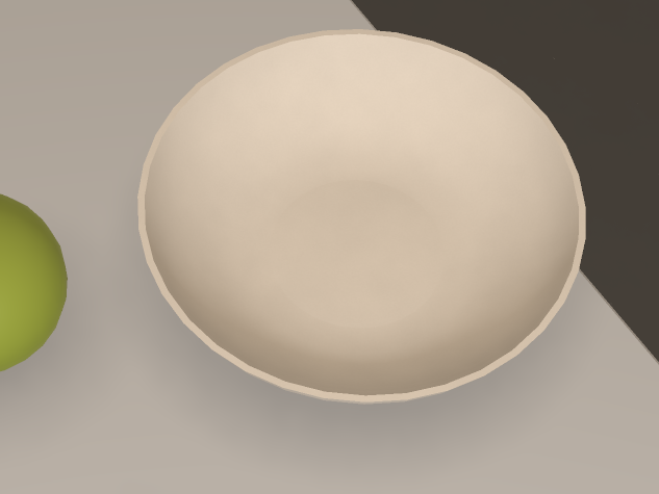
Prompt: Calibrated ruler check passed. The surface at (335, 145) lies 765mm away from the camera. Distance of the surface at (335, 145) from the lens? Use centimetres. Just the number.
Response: 76.5

